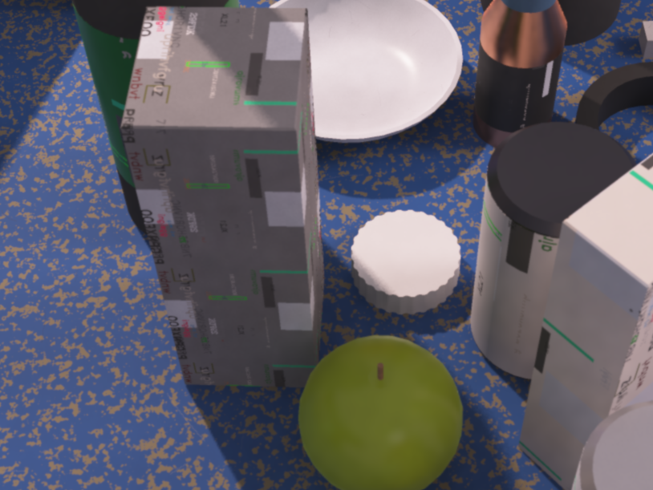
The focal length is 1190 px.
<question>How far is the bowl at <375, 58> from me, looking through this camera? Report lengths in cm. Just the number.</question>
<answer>72.3</answer>
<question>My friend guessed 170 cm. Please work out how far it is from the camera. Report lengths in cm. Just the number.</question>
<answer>72.3</answer>
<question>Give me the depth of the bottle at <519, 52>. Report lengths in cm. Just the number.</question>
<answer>61.9</answer>
